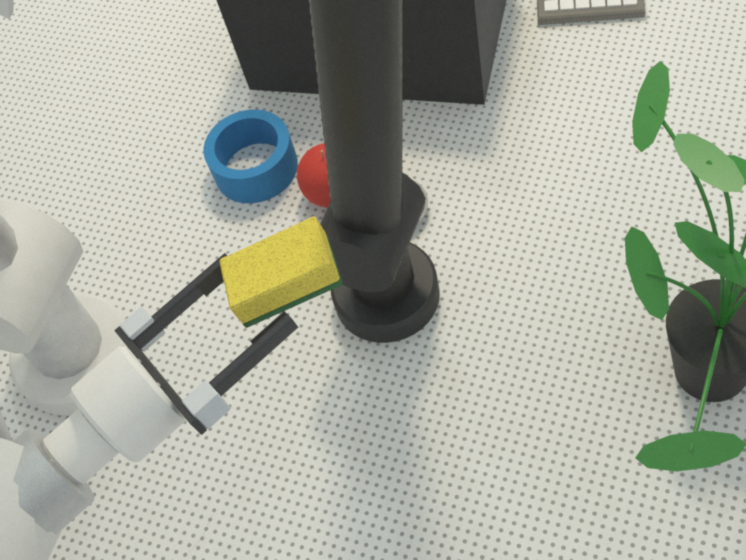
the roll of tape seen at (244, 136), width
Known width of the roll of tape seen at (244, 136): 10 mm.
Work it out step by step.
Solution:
10 mm can't be right, so I'll go by the picture.
Distance from the camera: about 122.3 cm
Edges: (212, 174), (290, 138)
Apparent size = sqrt((290 - 212)^2 + (174 - 138)^2) = 86 px
Focal length: about 1060 px
Real size = distance from the camera * apparent size / focal length = 122.3 * 86 / 1060 = 9.9 cm
